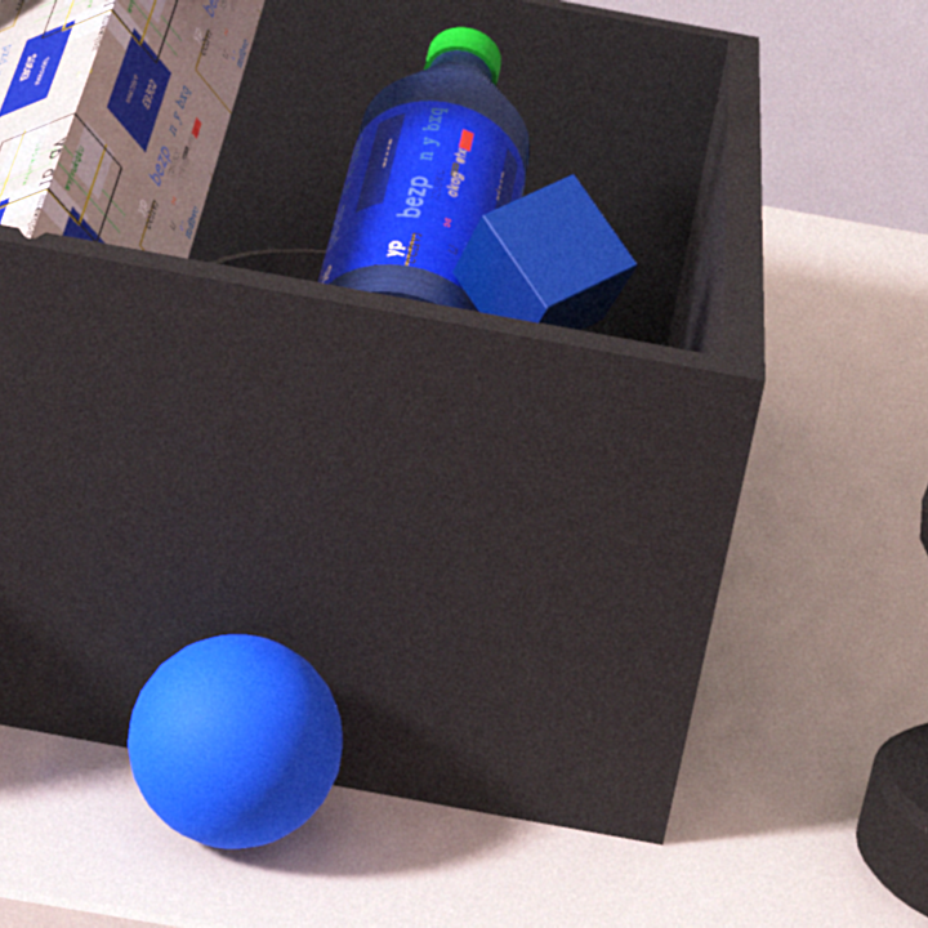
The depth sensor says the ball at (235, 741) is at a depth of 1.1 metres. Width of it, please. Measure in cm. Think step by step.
Distance ≈ 110.0 cm (as stated)
Opposite edges: (160, 817), (311, 666)
Apparent span = √((311 − 160)² + (817 − 666)²) = 214 px
Focal length ≈ 2740 px
Actual span = distance × apparent span ÷ focal length = 110.0 × 214 ÷ 2740 = 8.6 cm
